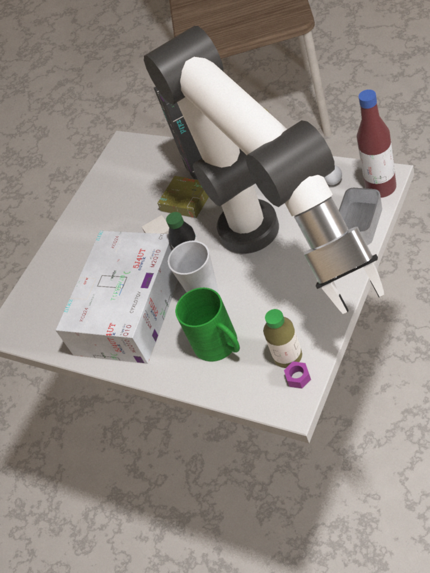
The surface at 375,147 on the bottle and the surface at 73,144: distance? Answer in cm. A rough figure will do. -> approx. 194 cm
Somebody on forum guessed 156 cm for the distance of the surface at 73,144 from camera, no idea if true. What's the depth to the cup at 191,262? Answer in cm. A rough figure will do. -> approx. 155 cm
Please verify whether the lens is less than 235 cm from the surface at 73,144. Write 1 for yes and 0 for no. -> 0
